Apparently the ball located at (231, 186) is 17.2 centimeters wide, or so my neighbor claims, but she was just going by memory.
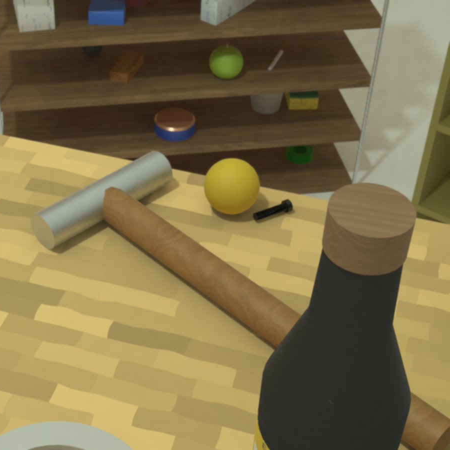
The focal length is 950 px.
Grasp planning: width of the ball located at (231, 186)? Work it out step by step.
Depth ~ 67.1 cm
Endpoints: (204, 186), (259, 186)
Span in pixels = 259 - 204 = 55 px
Actual span = depth * span in pixels / focal length = 67.1 * 55 / 950 = 3.9 cm
